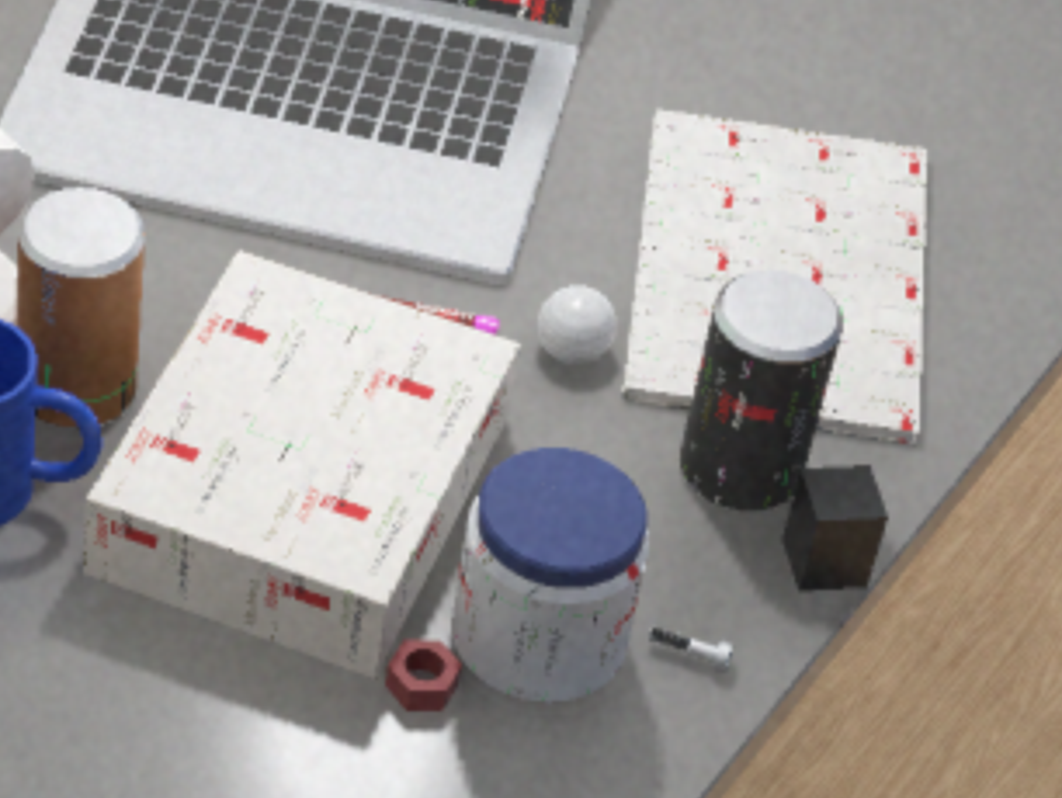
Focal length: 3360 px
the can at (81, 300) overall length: 0.11 meters
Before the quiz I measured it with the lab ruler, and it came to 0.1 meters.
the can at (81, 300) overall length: 0.1 meters
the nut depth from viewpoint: 1.49 meters
